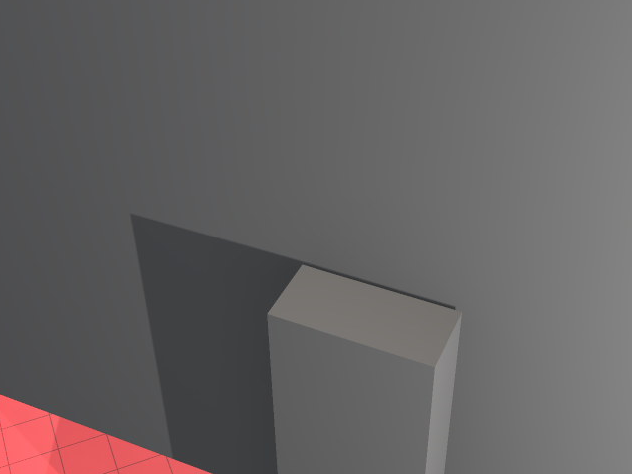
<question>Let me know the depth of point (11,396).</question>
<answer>45.9cm</answer>
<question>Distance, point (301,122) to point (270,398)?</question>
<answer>13.1cm</answer>
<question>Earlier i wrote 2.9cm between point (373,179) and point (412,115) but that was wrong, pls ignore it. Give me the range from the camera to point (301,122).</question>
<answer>28.6cm</answer>
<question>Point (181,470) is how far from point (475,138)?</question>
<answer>39.7cm</answer>
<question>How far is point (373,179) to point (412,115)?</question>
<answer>2.7cm</answer>
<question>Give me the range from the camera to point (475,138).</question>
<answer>26.2cm</answer>
